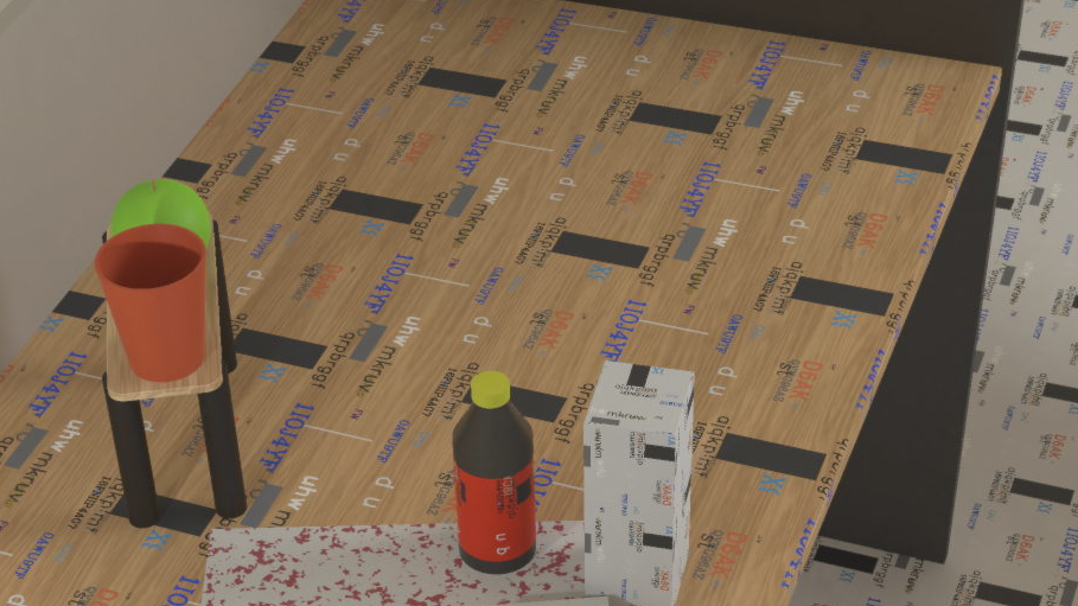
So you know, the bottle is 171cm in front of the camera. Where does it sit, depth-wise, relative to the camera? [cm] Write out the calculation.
Depth ≈ 171.0 cm (given)
Answer: 171.0 cm
